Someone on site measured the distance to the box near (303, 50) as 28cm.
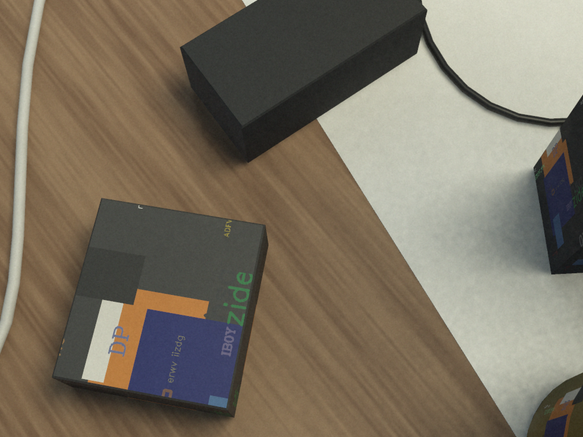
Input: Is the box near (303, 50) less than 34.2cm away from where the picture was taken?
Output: Yes.
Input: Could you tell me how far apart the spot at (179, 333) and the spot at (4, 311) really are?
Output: Approximately 6.9cm.
